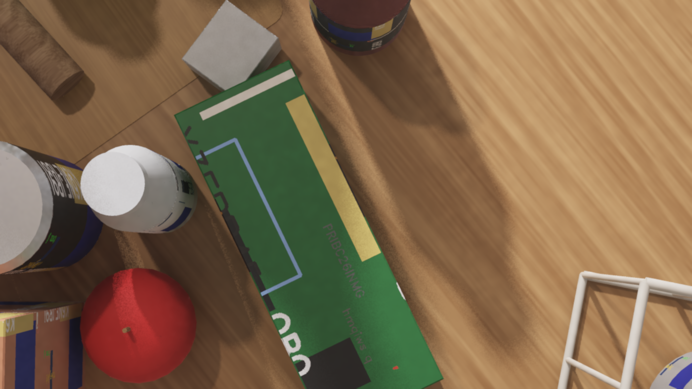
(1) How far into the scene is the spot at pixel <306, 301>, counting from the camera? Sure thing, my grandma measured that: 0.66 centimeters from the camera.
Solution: 0.66 centimeters can't be right. It looks like about 57.6 centimeters.
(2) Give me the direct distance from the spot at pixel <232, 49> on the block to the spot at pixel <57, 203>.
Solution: about 14 centimeters
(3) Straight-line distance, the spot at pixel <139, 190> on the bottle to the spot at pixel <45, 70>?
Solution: about 15.1 centimeters
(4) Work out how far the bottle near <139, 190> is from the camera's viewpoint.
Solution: about 51.6 centimeters
